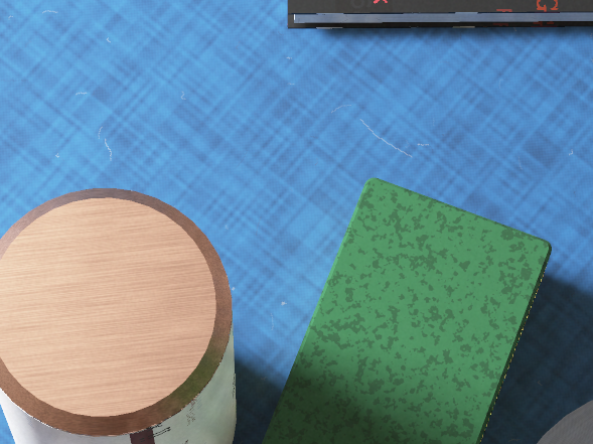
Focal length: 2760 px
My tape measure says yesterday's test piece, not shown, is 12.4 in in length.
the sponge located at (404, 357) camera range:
31.3 in.
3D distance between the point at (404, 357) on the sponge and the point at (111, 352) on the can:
4.9 in.
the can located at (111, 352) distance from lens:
27.6 in.
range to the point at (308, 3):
33.4 in.
